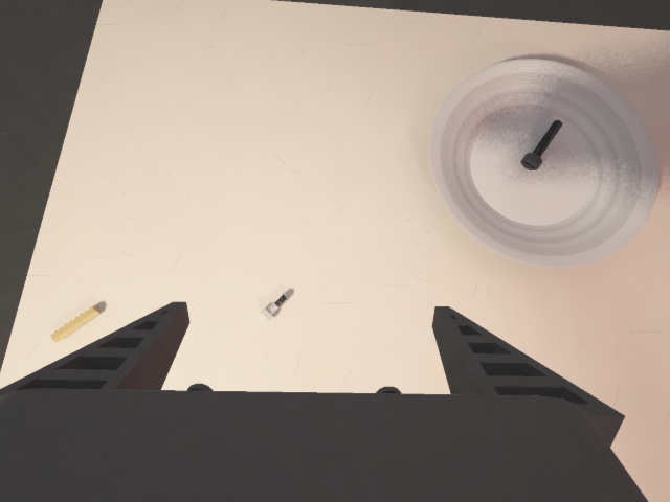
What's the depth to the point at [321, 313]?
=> About 0.319 metres.
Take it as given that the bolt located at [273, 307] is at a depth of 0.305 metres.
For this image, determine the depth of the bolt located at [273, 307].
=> It's 0.305 metres, as stated.
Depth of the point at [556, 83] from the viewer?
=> Depth: 0.341 metres.
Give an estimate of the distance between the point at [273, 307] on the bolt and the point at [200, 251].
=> 0.078 metres
